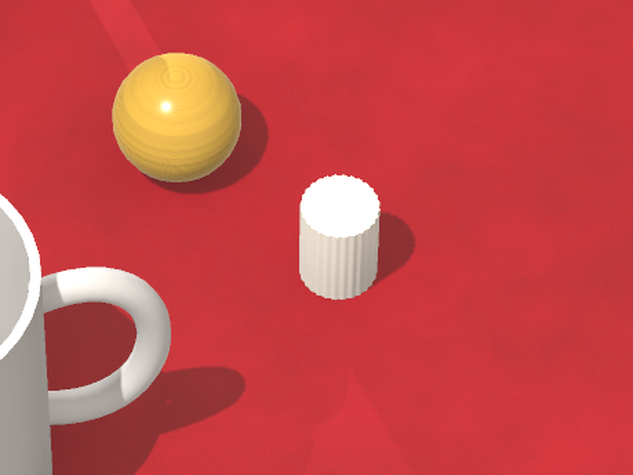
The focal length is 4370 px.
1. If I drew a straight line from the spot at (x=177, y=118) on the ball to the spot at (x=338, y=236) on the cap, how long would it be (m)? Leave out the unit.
0.06
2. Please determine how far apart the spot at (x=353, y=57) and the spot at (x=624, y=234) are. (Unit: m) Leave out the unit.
0.11
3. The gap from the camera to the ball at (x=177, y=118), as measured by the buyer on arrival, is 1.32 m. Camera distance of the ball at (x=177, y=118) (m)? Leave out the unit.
1.32
